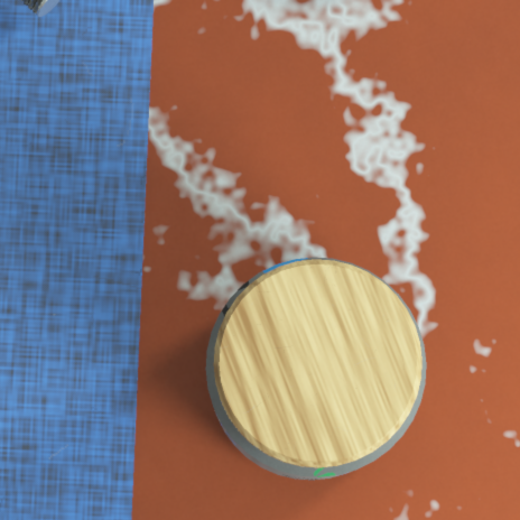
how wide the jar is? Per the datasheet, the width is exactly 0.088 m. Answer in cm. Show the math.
Actual span ≈ 8.8 cm, as given
Answer: 8.8 cm
